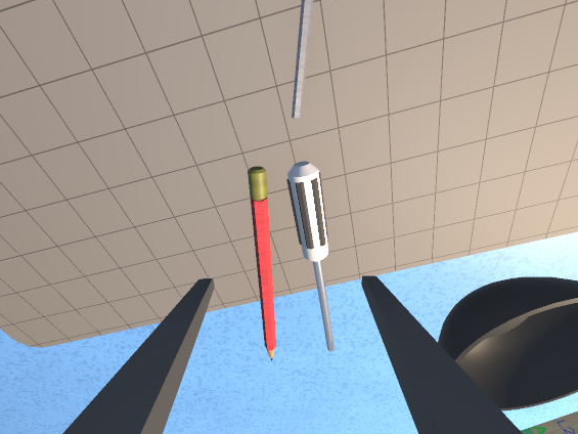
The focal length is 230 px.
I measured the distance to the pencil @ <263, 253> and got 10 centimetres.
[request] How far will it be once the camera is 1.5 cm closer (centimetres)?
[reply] 8.5 cm
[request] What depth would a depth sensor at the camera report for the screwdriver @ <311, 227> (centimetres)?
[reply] 8.8 cm
